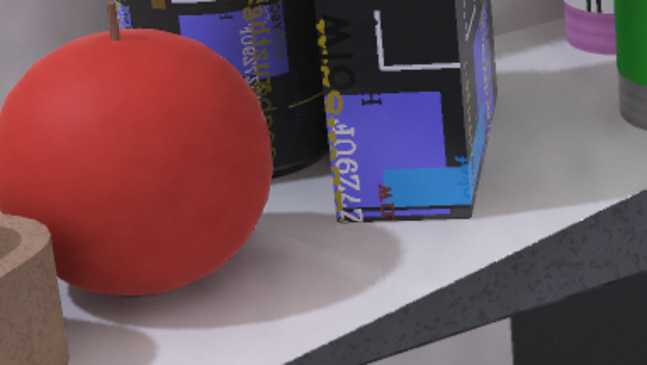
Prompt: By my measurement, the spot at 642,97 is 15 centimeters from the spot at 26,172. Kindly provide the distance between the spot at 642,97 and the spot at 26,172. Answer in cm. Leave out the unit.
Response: 15

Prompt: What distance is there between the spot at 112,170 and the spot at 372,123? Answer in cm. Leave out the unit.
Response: 6.7

